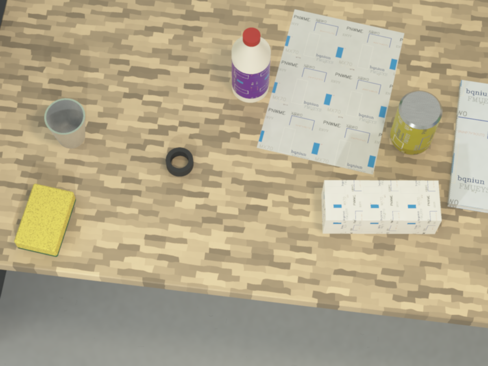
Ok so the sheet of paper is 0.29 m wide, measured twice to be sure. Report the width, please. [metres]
0.29
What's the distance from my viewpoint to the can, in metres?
2.35
